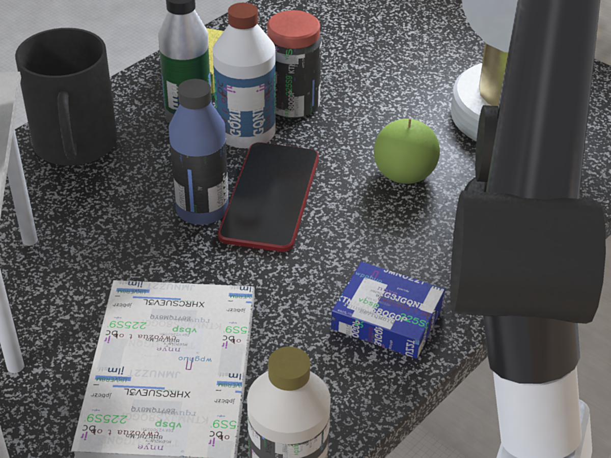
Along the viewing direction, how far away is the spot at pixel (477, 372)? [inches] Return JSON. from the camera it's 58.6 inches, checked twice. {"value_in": 58.6}
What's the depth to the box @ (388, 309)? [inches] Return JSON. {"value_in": 31.6}
